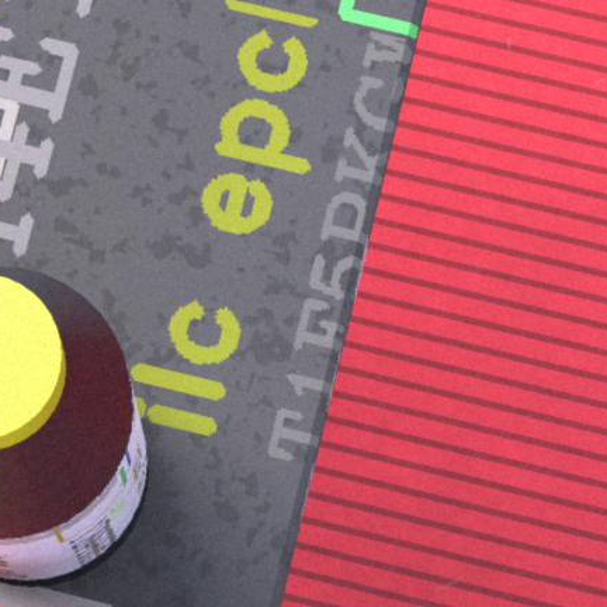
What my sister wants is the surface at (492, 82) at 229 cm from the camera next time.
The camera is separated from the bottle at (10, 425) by 55 cm.
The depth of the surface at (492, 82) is 166 cm.
